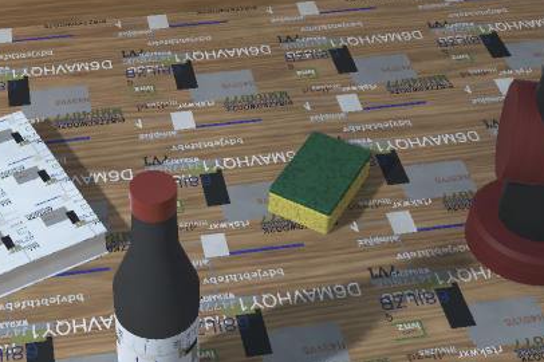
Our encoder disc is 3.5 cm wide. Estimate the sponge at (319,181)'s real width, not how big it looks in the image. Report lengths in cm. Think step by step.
Depth: about 92.5 cm
Edge pixels: (291, 161), (349, 201)
Apparent size = sqrt((349 - 291)^2 + (201 - 161)^2) = 70 px
Focal length: about 1000 px
Physical size = depth * apparent size / focal length = 92.5 * 70 / 1000 = 6.5 cm
